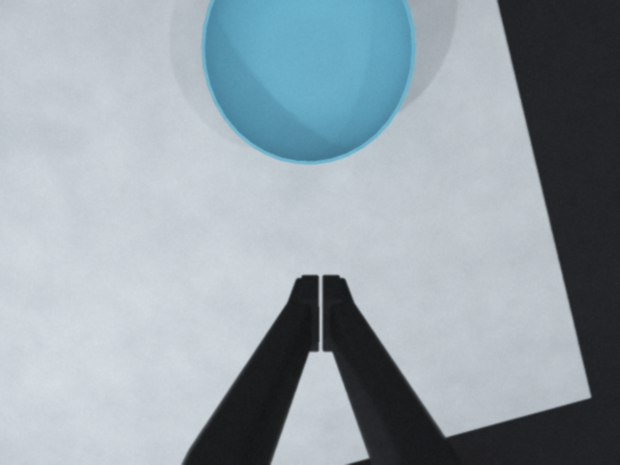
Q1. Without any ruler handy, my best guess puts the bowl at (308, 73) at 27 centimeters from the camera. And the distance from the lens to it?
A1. Approximately 36 centimeters.

